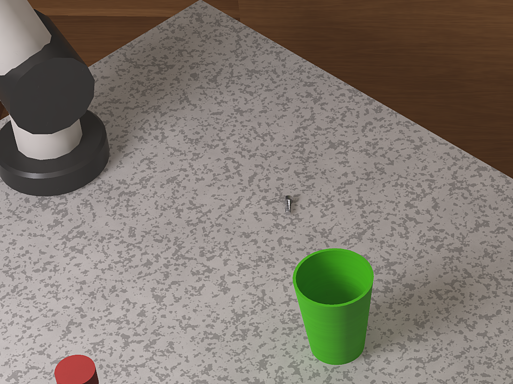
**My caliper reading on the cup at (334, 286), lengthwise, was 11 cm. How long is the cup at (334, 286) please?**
11 cm

